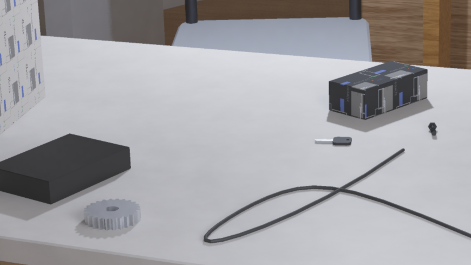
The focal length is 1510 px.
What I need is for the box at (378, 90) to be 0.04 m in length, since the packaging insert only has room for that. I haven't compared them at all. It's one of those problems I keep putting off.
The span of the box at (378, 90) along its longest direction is 0.14 m.
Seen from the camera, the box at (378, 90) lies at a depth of 1.89 m.
